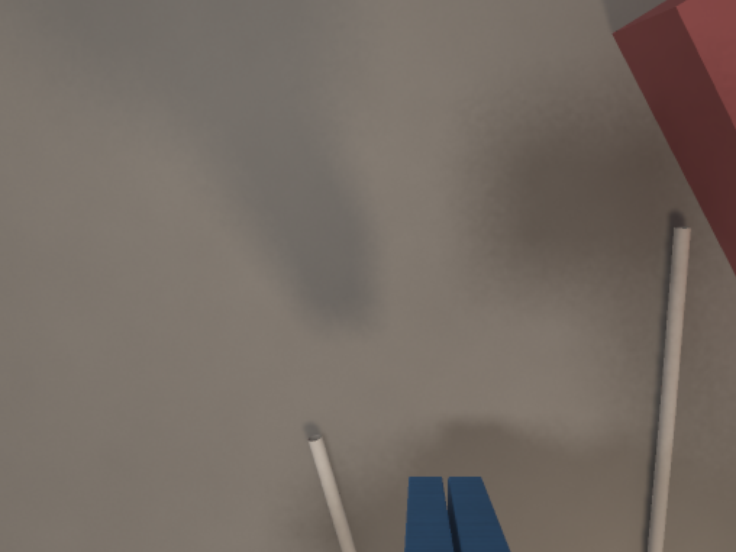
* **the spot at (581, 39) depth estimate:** 6.1 in
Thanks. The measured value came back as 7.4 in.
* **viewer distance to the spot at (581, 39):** 7.4 in
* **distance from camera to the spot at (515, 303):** 7.9 in
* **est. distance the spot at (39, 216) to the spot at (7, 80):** 1.4 in
